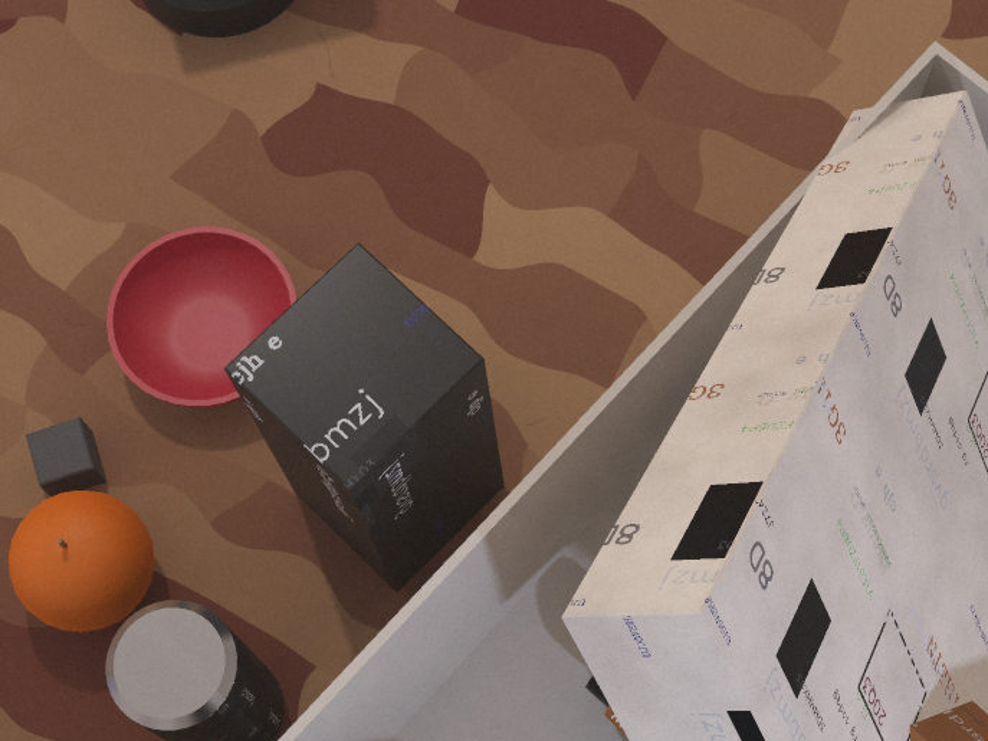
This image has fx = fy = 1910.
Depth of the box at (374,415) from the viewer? Roughly 732 millimeters from the viewpoint.
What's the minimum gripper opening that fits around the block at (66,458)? Somewhere near 29 millimeters.
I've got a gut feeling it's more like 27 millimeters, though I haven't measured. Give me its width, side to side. About 29 millimeters across.
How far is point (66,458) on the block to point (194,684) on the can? 187 millimeters or so.
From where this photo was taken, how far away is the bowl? It's roughly 946 millimeters from the lens.
